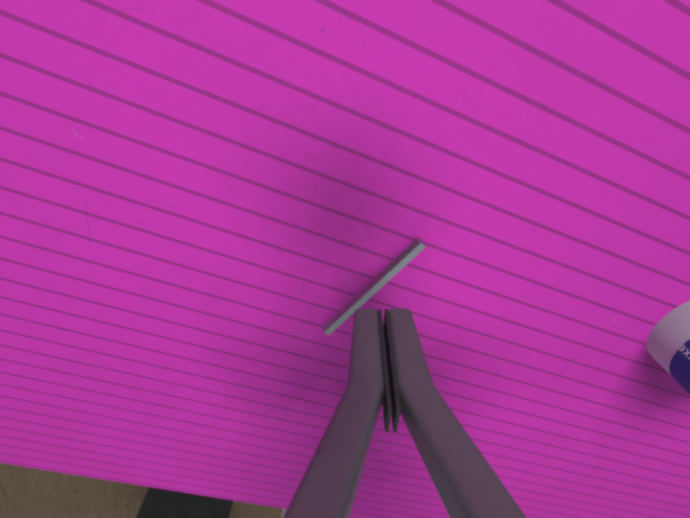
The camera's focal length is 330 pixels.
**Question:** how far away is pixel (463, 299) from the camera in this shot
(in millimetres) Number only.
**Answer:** 162

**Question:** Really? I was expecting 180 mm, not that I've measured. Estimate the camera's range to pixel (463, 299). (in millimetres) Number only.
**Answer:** 162

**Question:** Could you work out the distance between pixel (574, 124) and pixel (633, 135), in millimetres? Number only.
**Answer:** 23

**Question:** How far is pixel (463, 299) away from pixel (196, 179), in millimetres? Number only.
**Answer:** 129

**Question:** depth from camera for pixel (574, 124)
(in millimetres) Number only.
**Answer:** 118

